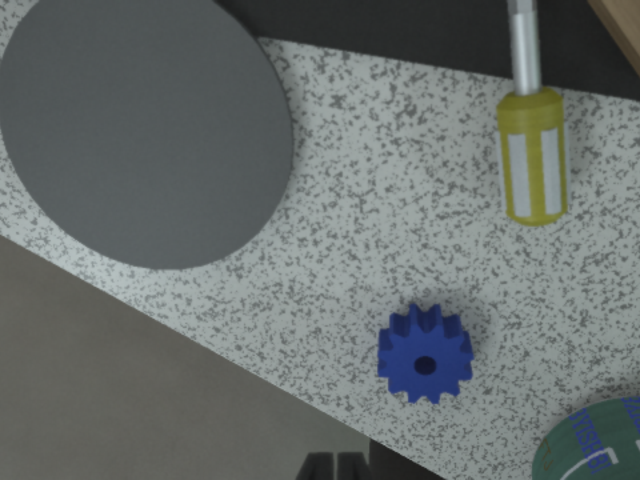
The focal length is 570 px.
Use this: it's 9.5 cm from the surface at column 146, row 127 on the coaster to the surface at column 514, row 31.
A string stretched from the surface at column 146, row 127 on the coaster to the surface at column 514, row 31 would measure 9.5 cm.
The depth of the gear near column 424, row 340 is 16.2 cm.
